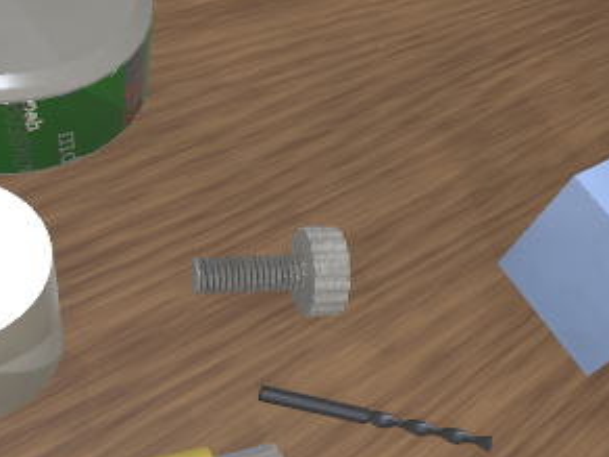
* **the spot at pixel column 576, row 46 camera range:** 30 centimeters
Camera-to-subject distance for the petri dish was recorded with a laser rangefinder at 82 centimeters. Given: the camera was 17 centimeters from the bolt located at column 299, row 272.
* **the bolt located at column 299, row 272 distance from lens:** 17 centimeters
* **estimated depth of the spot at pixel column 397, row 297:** 19 centimeters
